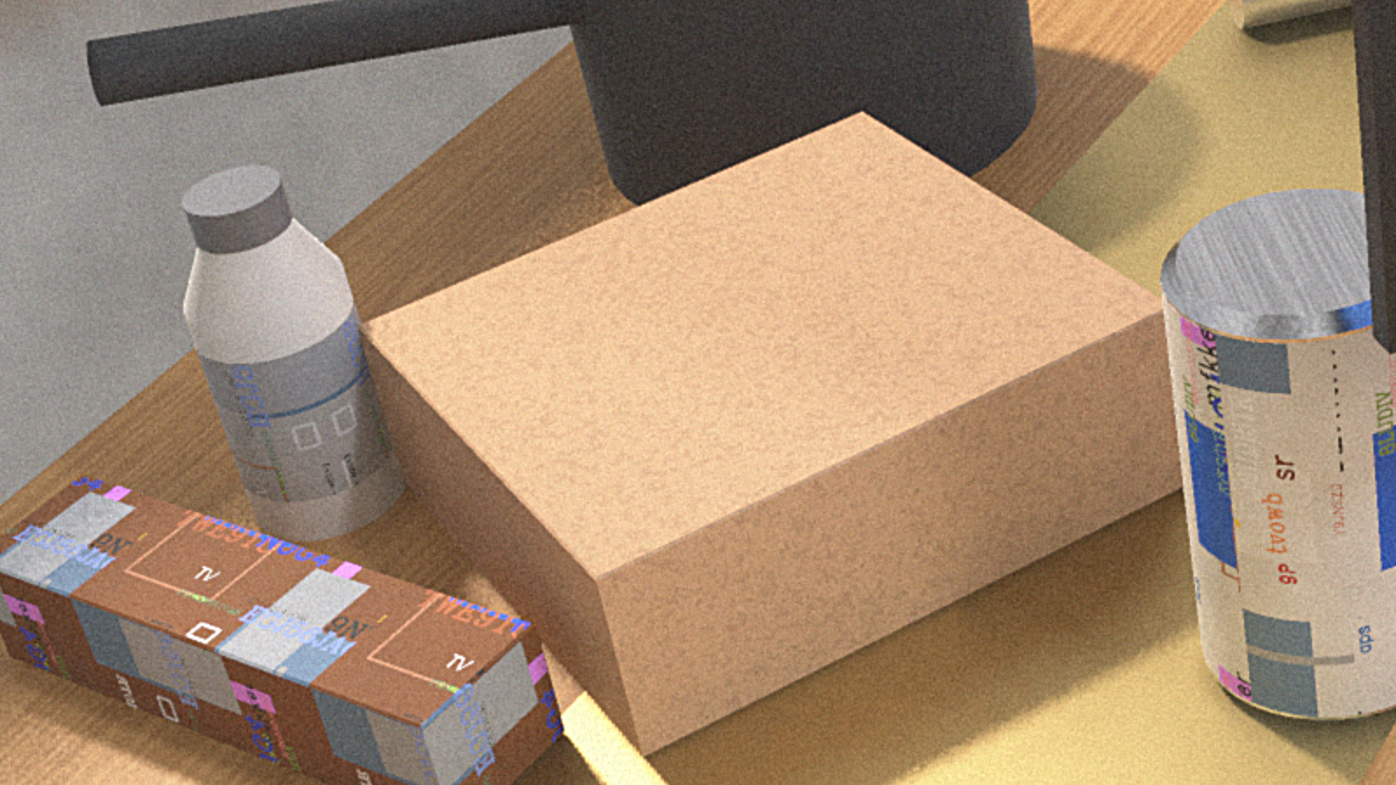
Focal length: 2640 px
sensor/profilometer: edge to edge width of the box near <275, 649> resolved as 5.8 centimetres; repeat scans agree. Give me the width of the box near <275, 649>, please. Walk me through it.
Actual size ≈ 5.8 cm (from the question)
There's nothing to calculate: the width is 5.8 cm.
